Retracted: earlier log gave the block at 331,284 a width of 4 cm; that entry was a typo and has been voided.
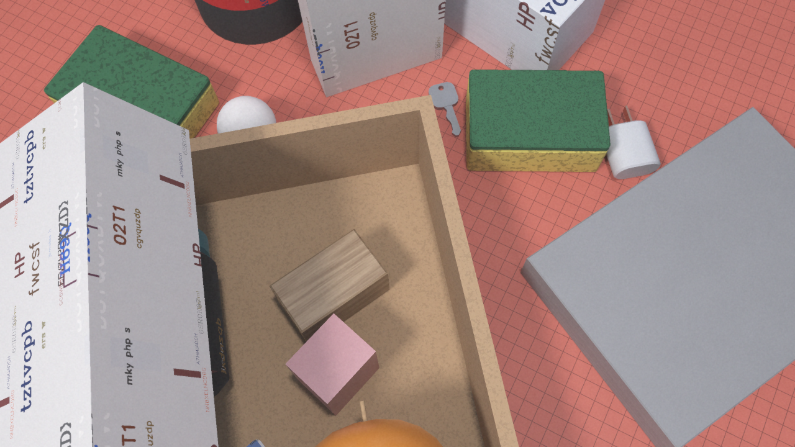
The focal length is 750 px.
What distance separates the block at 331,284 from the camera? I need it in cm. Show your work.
Real size ≈ 6.2 cm
Opposite edges: (288, 315), (375, 257)
Apparent size = √((375 − 288)² + (315 − 257)²) = 105 px
Depth = focal length × real size ÷ apparent size = 750 × 6.2 ÷ 105 = 44.3 cm
